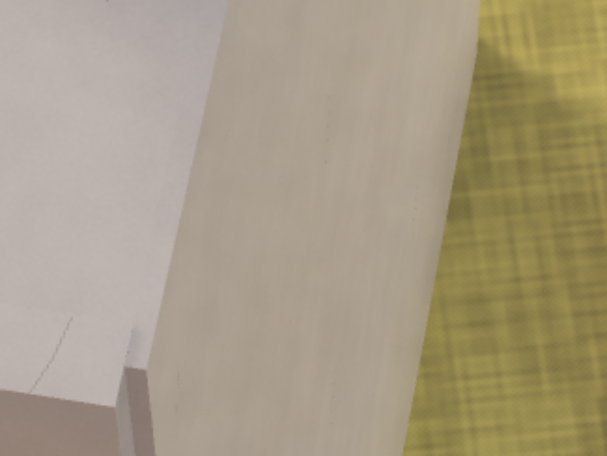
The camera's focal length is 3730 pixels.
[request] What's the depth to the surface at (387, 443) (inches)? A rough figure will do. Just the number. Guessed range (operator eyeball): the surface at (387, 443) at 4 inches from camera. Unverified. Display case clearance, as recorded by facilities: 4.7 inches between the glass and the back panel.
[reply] 46
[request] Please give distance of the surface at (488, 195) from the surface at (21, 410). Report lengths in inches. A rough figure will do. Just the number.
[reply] 29
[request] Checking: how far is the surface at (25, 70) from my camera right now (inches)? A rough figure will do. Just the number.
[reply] 24
